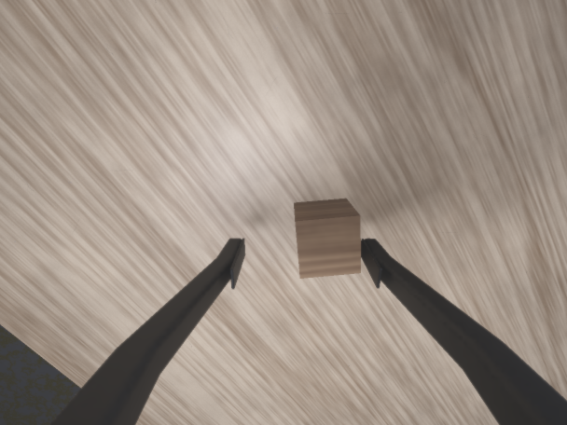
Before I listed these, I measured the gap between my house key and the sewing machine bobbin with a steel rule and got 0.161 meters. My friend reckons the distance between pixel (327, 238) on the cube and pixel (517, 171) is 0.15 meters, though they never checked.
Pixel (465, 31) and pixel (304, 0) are 0.111 meters apart.
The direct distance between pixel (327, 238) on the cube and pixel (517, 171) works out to 0.166 meters.
